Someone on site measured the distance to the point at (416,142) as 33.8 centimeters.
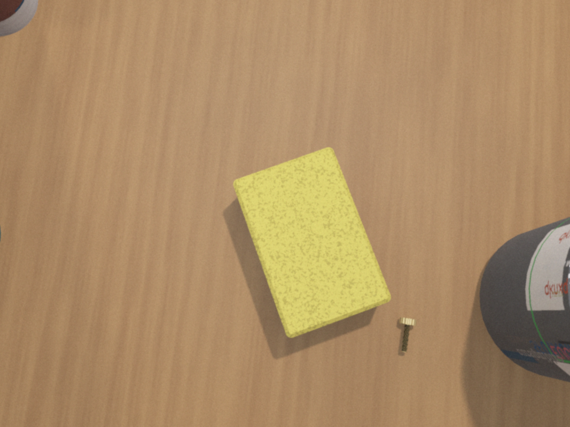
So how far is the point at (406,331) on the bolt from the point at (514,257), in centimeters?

7.3 centimeters

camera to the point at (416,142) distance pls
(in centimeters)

33.8 centimeters

